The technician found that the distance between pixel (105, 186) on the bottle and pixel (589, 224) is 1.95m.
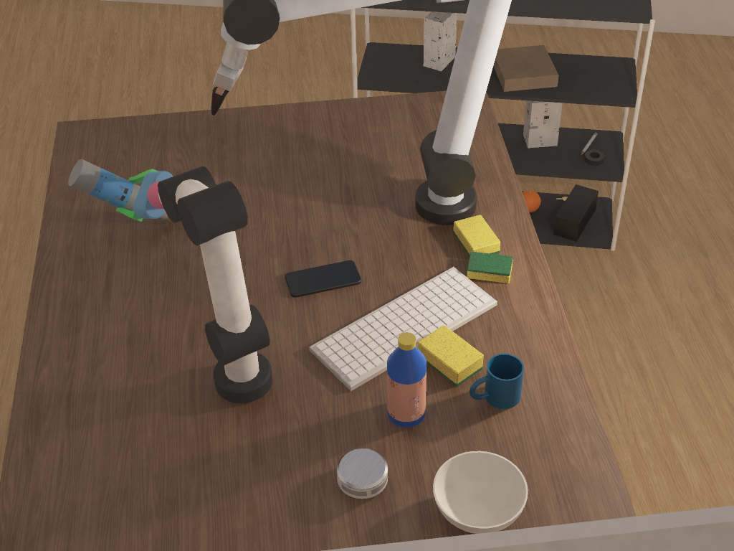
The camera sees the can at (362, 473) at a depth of 1.83m.
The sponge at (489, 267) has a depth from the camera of 2.21m.
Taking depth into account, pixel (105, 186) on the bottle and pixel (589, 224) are 1.95m apart.
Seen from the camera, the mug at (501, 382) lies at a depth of 1.93m.
